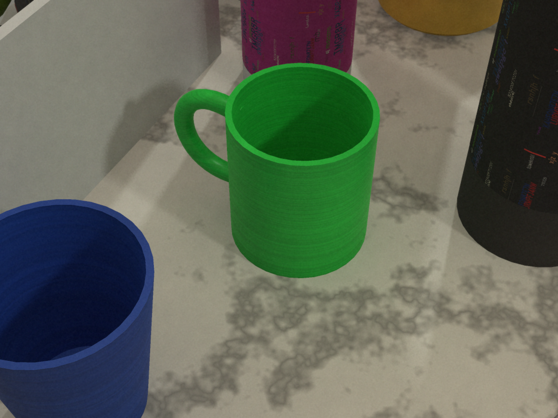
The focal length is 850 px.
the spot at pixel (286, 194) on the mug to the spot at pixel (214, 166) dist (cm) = 7.5
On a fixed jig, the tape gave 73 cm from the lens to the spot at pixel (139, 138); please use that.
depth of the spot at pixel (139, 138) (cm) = 73
